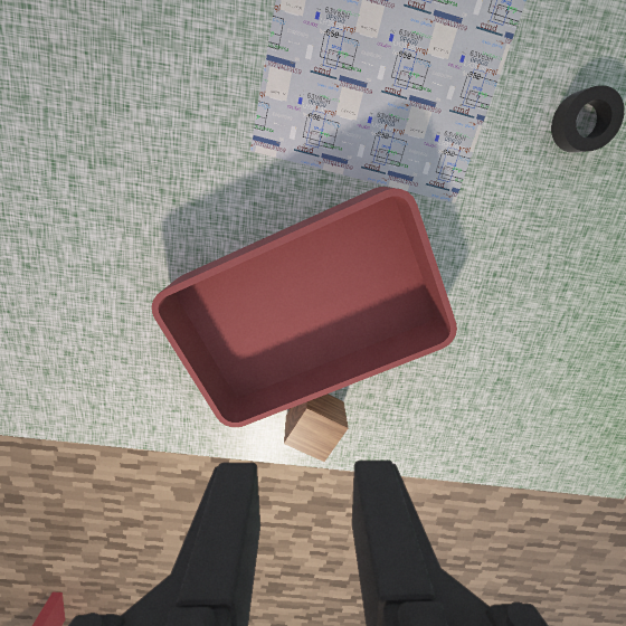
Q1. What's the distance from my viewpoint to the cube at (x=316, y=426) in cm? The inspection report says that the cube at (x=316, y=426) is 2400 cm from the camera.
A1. Roughly 41.2 cm. The 2400 cm figure must have the wrong number or unit.

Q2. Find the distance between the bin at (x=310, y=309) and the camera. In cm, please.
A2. about 41.8 cm

